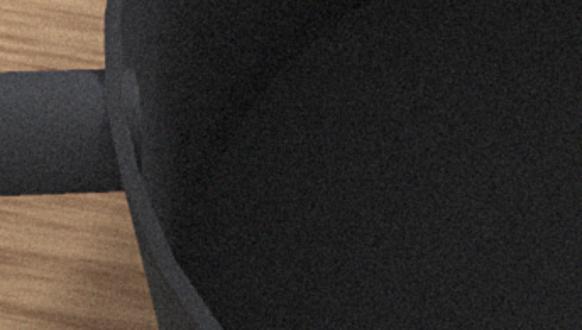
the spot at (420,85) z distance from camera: 0.521 meters
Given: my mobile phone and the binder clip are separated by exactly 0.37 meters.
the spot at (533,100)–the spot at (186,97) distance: 0.09 meters
